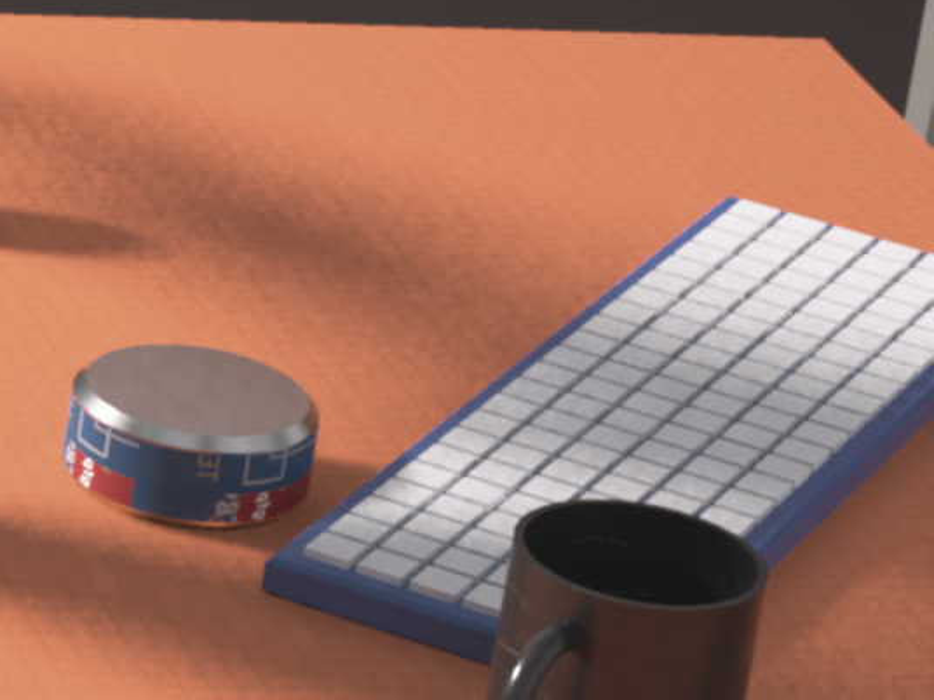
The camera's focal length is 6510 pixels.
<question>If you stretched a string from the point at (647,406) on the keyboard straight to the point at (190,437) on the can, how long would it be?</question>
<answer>approximately 0.2 meters</answer>
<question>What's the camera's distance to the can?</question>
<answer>approximately 2.18 meters</answer>
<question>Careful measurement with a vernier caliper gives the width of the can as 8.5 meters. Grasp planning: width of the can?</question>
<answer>8.5 meters can't be right. It looks like about 0.08 meters.</answer>
